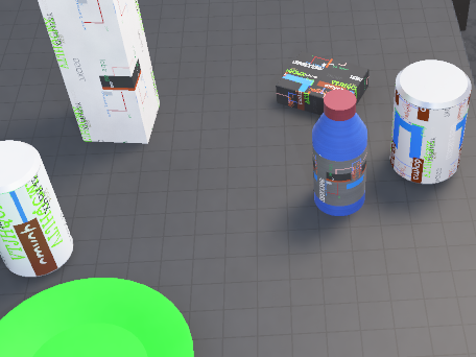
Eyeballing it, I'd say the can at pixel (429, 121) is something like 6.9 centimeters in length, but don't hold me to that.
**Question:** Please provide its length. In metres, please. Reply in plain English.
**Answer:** Along its longest axis, the can at pixel (429, 121) measures 0.125 m.

